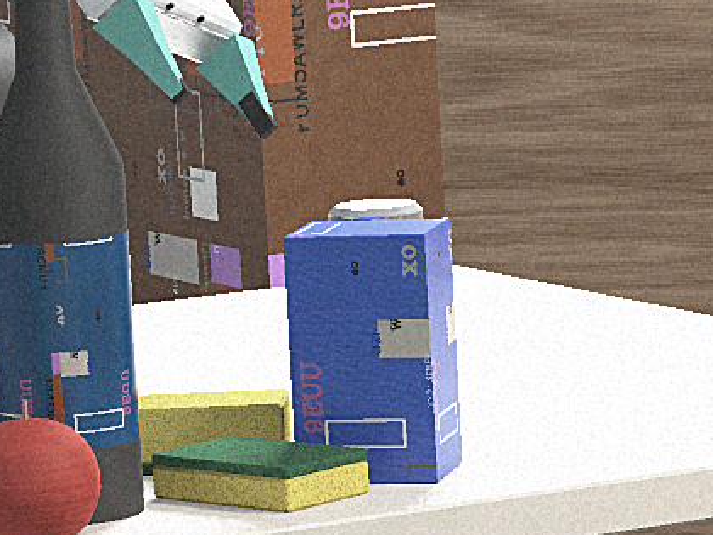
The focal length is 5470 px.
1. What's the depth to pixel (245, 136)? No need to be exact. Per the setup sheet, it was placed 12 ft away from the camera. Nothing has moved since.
It's 12 ft, as stated.
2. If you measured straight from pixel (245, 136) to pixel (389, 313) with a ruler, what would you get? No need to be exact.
5 ft
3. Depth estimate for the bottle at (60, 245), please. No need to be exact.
7 ft.
